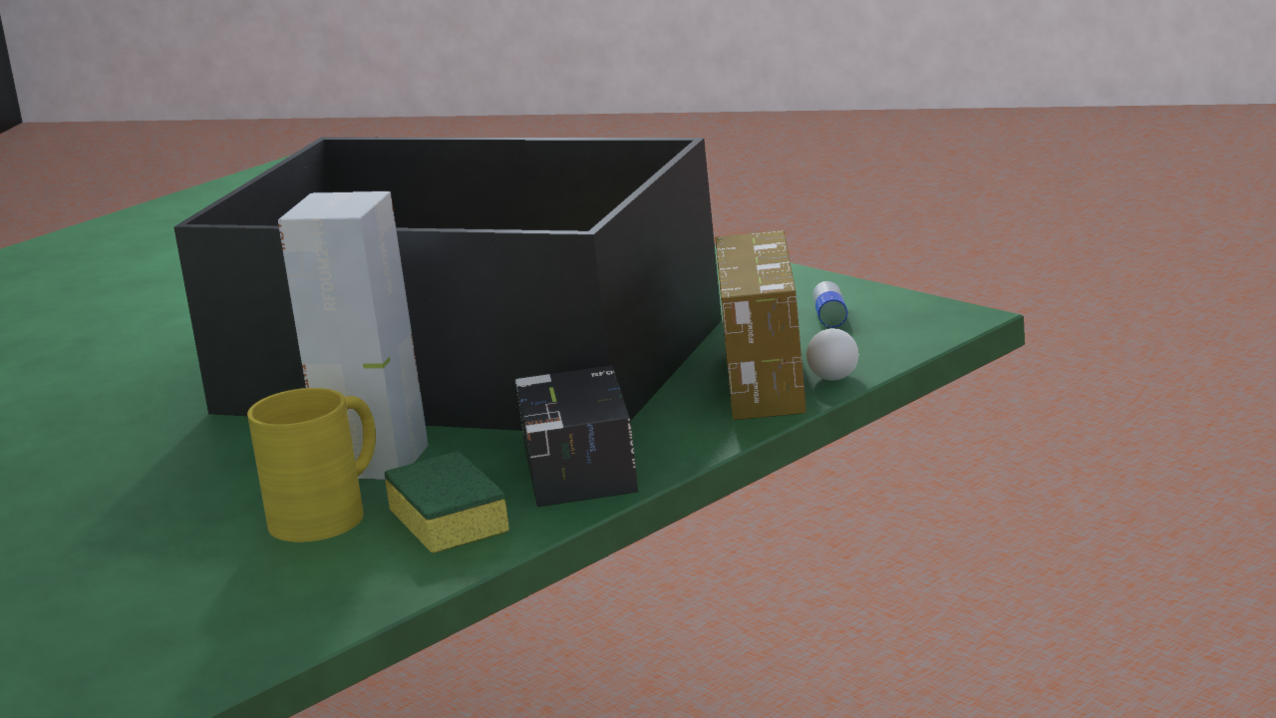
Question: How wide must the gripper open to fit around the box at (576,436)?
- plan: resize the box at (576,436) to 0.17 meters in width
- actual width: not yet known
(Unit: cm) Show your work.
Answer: Distance from the camera ≈ 171.8 cm
Endpoints: (525, 443), (630, 428)
Size in the image = √((630 − 525)² + (443 − 428)²) = 106 px
Focal length ≈ 2310 px
Physical size = distance from the camera × size in the image / focal length = 171.8 × 106 / 2310 = 7.9 cm
